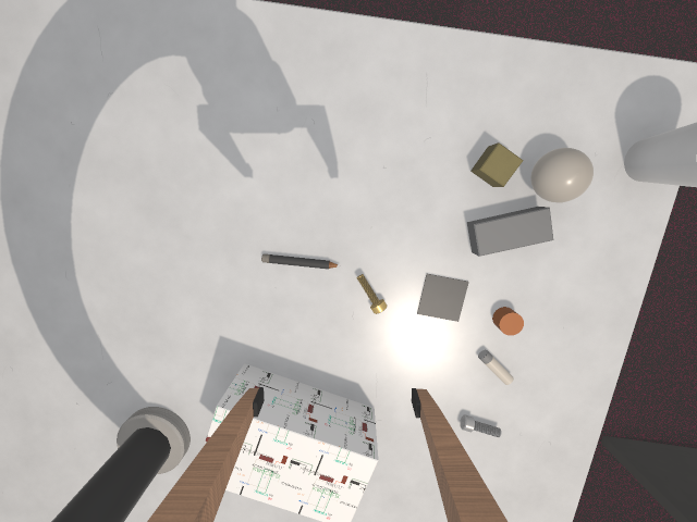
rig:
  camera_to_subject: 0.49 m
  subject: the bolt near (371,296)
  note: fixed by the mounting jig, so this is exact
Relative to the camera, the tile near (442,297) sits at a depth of 0.5 m.
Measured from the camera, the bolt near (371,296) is 0.49 m away.
